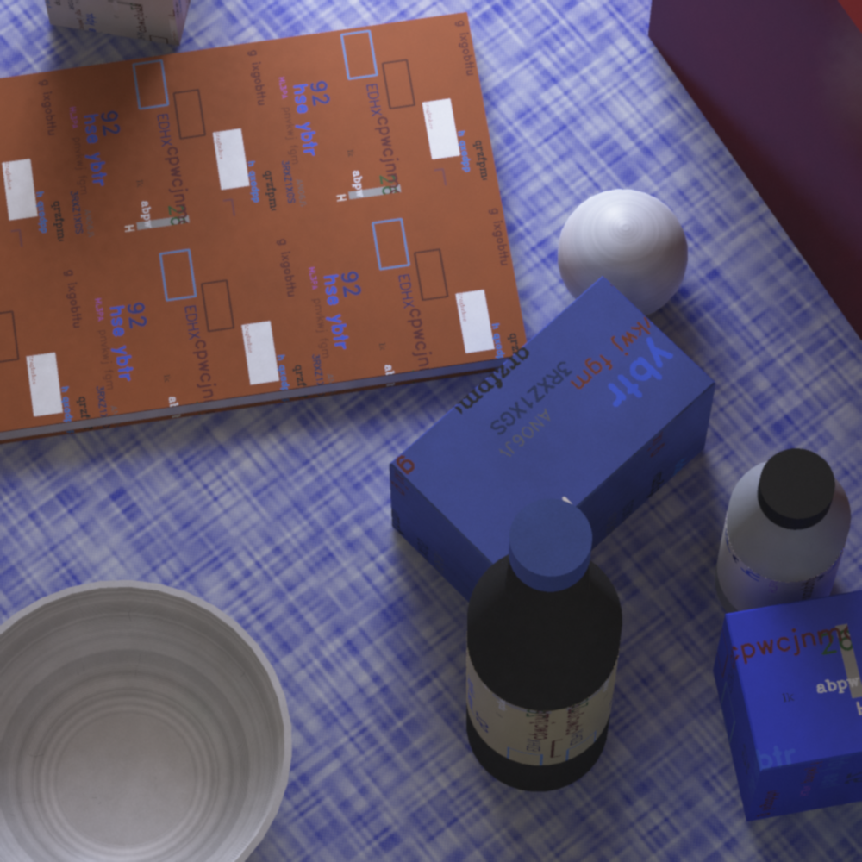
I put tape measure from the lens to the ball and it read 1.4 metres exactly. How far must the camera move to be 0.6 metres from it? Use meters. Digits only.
0.8

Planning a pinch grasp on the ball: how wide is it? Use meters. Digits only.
0.05

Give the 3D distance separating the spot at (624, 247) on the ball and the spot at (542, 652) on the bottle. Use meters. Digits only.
0.22

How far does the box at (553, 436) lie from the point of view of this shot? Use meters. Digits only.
1.35

